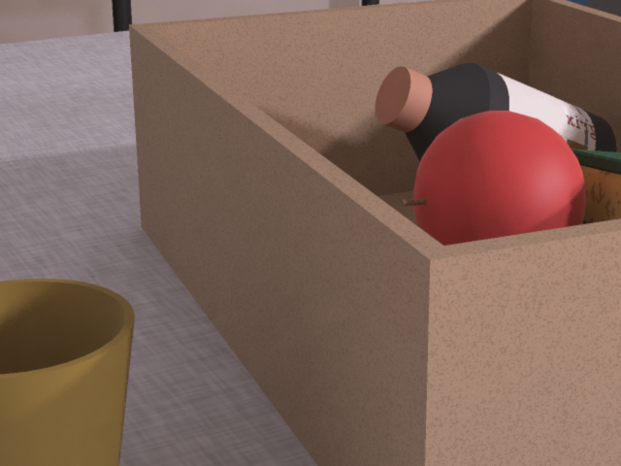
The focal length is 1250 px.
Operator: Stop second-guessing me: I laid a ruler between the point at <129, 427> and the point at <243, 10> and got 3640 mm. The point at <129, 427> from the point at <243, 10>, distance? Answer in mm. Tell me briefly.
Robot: I'll go with the given 3640 mm.
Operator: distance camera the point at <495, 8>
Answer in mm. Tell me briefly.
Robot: The depth is 1001 mm.
